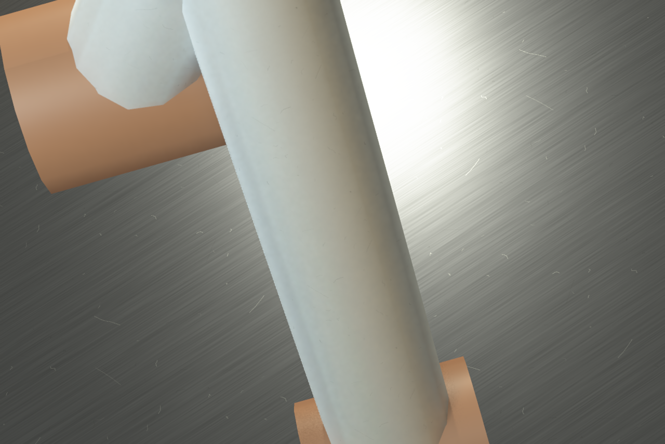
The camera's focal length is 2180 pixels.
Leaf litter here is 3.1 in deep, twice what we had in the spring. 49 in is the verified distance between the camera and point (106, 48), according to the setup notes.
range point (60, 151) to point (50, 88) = 1.5 in.
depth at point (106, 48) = 49 in.
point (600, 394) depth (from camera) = 69.6 in.
